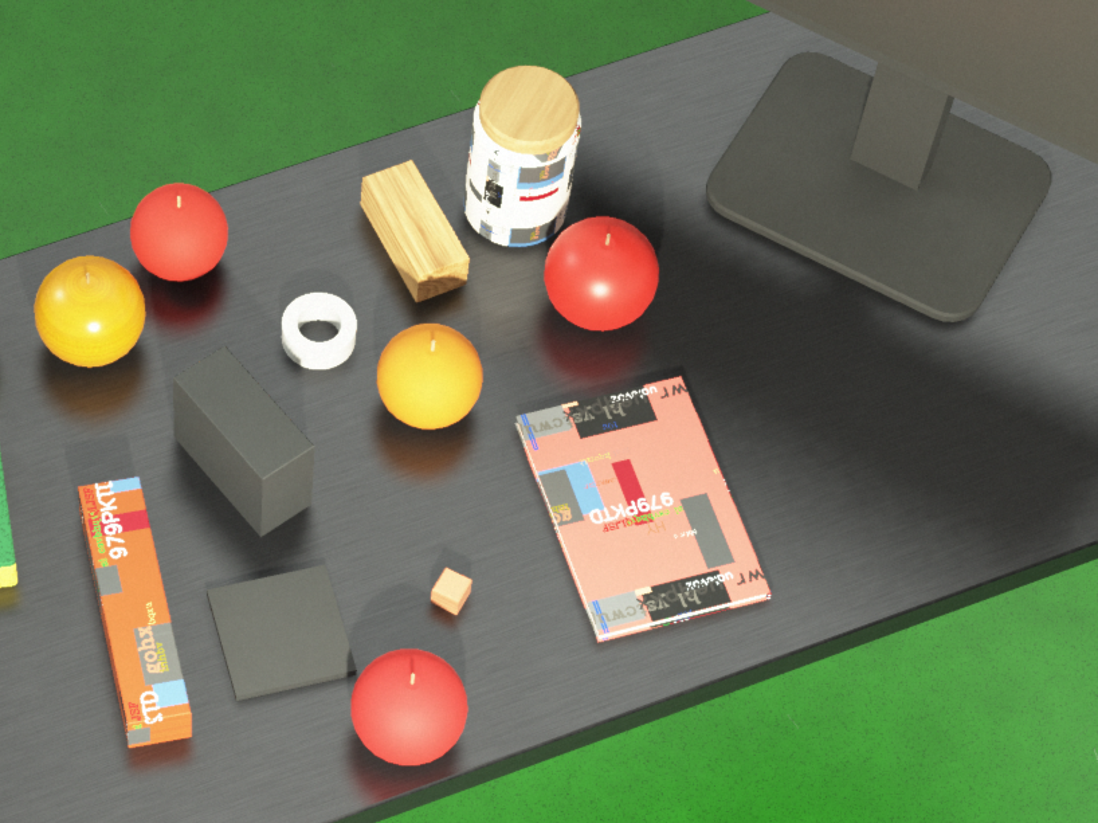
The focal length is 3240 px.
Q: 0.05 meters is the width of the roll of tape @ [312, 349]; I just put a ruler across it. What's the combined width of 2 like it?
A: 0.1 meters
